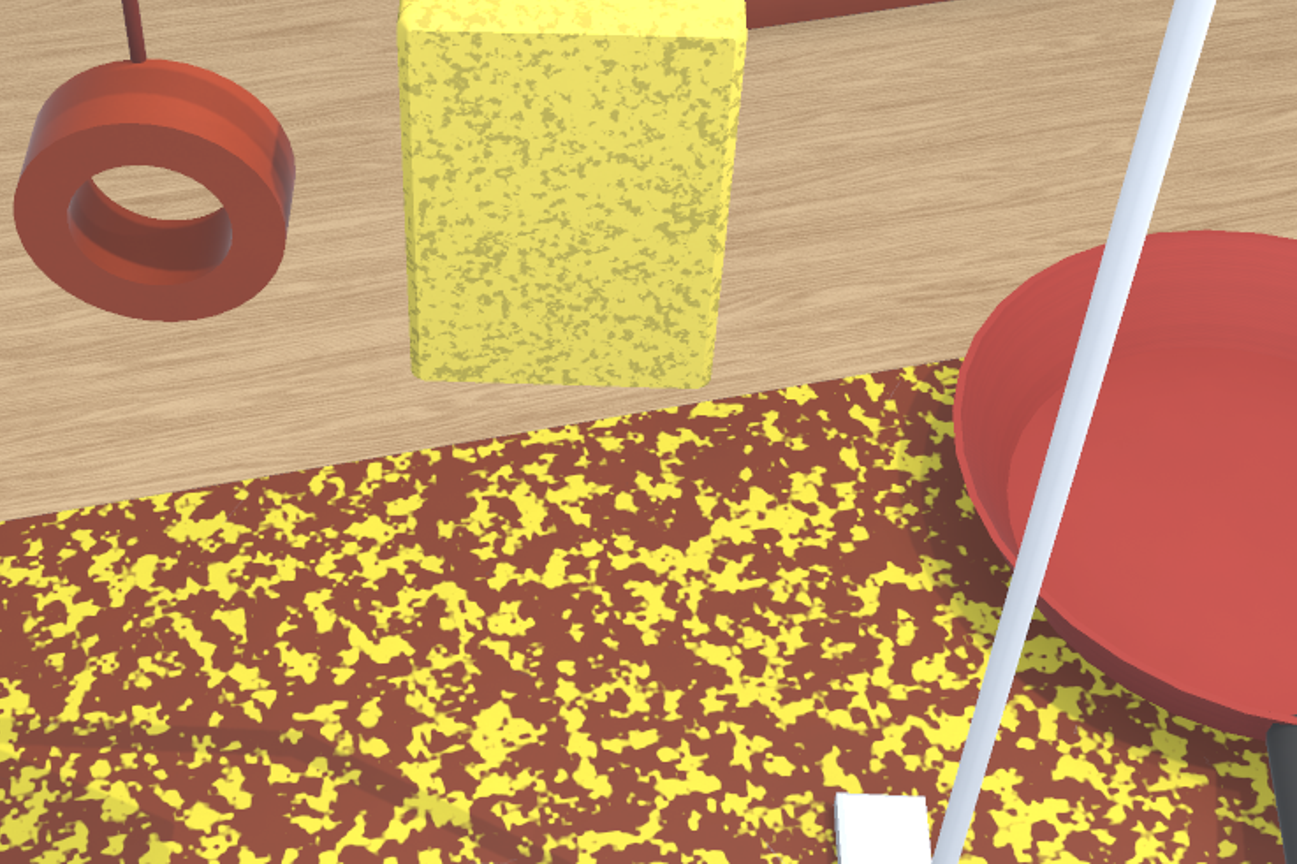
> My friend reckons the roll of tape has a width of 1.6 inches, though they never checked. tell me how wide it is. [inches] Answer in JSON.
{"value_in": 2}
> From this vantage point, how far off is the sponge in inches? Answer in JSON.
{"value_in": 15.2}
